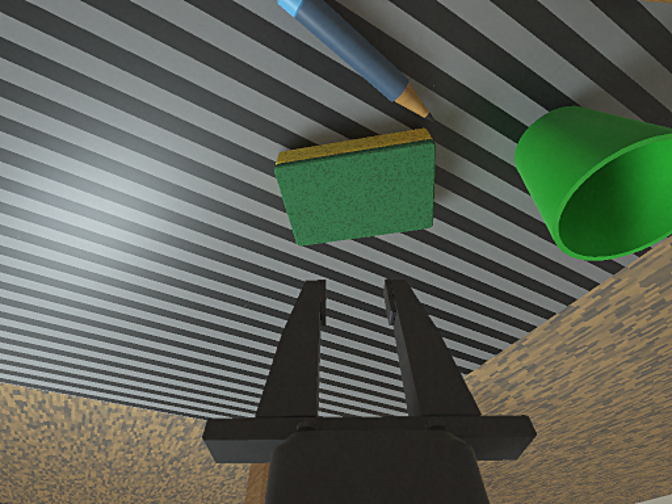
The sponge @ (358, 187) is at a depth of 22 centimetres.
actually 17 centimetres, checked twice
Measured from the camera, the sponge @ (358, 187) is 17 centimetres away.
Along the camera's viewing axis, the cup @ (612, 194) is 16 centimetres out.
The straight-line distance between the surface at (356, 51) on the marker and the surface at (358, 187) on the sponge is 6 centimetres.
